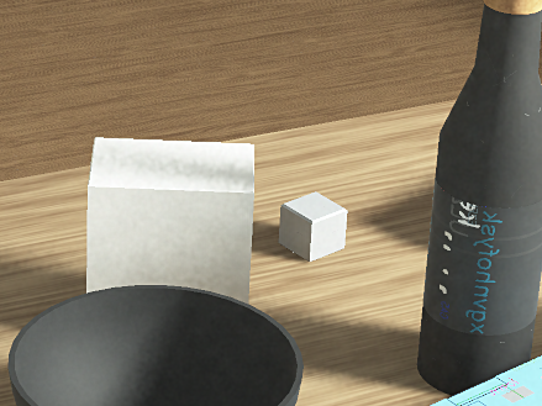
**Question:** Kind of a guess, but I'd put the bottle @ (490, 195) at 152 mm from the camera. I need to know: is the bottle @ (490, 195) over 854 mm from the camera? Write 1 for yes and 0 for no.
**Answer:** 1

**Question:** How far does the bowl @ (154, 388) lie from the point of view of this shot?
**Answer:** Looks like 1134 mm.

